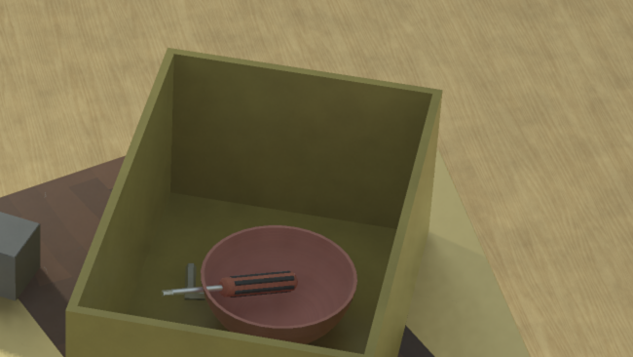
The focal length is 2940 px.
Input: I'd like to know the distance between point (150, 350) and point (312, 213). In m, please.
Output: Approx. 0.4 meters.
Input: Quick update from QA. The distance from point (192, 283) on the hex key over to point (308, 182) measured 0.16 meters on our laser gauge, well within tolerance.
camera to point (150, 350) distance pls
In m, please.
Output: Approx. 2.45 meters.
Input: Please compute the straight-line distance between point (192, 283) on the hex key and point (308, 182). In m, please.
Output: 0.16 meters.
